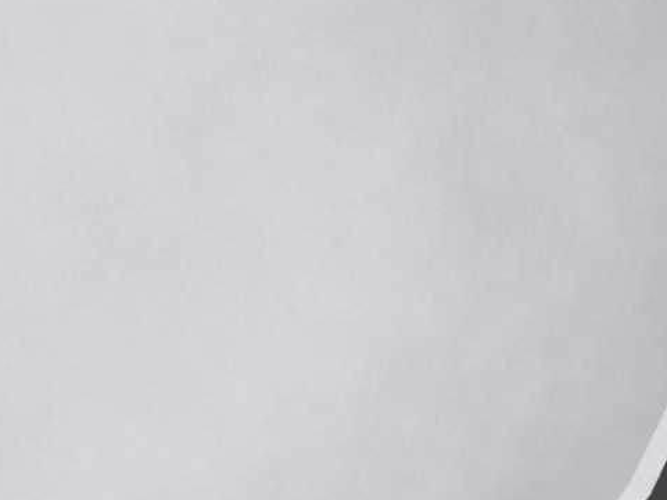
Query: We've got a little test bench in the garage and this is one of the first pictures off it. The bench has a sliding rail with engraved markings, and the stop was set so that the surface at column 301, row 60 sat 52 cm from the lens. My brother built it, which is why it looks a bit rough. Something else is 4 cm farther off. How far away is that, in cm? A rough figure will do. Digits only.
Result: 56
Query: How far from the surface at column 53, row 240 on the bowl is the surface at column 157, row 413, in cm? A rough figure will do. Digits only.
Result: 3
